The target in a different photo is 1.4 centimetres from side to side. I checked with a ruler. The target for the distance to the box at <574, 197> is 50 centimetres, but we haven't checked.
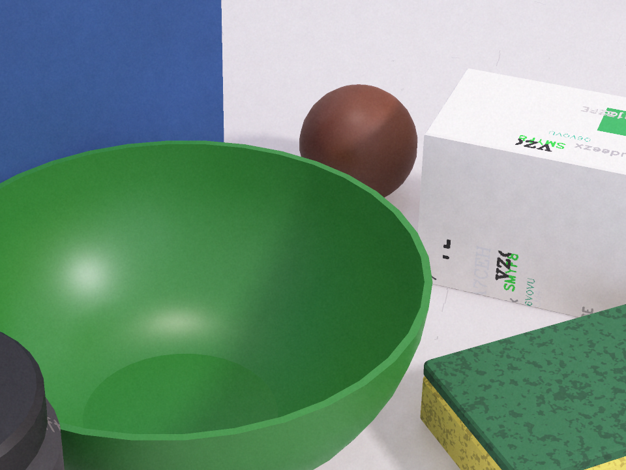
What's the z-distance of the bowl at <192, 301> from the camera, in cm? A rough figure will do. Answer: 64 centimetres from the camera.
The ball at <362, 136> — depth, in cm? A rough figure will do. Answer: It's about 70 centimetres away.
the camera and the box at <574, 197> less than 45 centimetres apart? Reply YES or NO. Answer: NO
